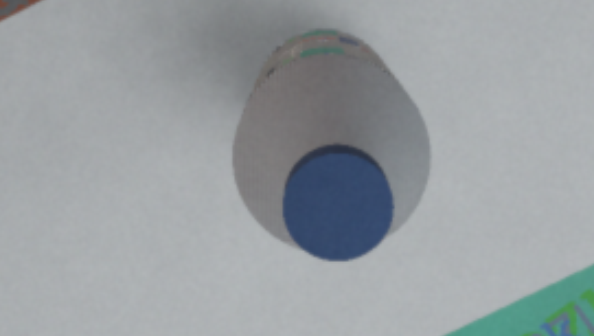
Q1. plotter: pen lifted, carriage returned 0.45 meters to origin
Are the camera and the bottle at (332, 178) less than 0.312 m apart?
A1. yes

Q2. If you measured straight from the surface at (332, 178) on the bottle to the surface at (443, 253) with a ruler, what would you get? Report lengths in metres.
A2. 0.238 m

